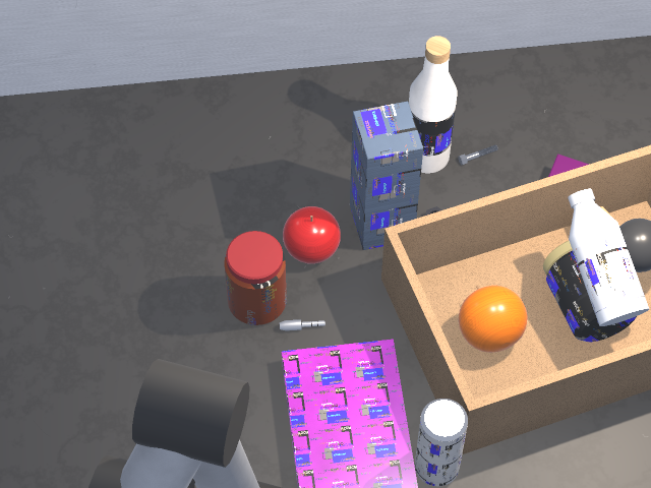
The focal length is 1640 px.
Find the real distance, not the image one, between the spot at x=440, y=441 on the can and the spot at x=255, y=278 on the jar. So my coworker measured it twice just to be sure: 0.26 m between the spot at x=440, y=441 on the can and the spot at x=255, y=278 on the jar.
0.26 m.
